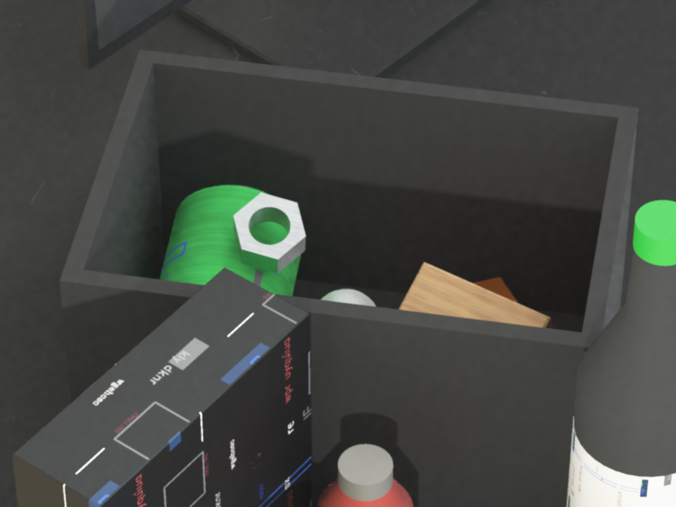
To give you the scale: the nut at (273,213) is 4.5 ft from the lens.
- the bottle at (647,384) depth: 3.9 ft
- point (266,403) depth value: 4.1 ft
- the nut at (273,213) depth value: 4.5 ft
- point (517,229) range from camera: 4.7 ft
